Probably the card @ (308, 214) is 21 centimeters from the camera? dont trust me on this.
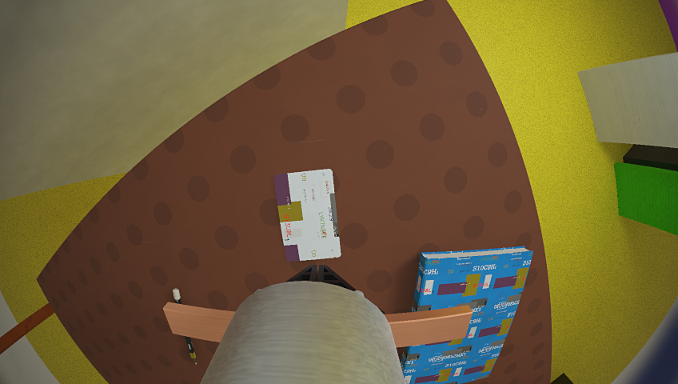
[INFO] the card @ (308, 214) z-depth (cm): 25
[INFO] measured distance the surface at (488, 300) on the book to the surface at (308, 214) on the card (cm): 22
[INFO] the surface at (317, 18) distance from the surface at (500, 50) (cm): 98
